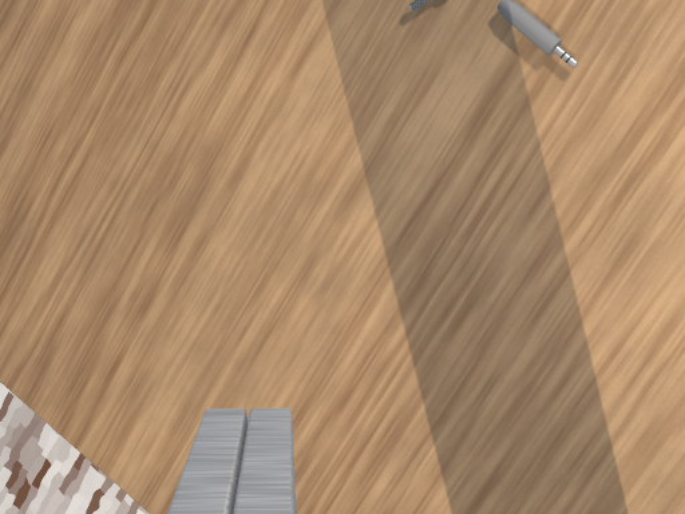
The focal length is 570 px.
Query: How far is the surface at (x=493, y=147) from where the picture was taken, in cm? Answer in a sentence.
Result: Seen from the camera, the surface at (x=493, y=147) lies at a depth of 30.4 centimeters.
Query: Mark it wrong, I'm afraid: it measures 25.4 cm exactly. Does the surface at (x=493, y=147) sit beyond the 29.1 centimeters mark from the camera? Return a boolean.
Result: False
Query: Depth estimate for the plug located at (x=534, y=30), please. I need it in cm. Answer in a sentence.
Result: The distance between the lens and the plug located at (x=534, y=30) is 24.3 centimeters.
